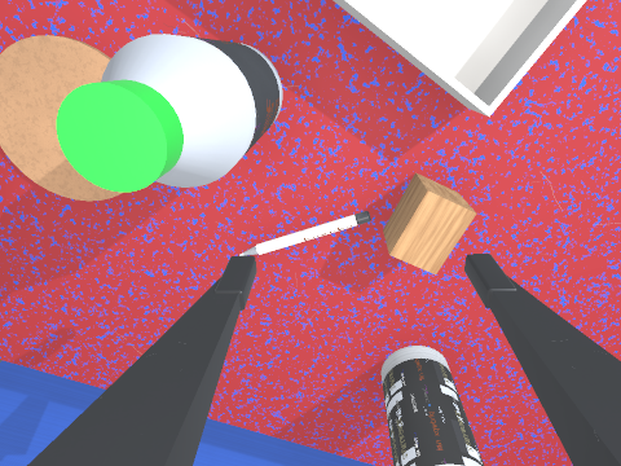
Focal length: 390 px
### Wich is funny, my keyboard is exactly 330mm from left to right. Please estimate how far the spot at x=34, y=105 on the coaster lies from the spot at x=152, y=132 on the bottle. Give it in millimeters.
202

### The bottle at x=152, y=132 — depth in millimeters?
110

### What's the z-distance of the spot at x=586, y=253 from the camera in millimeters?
278

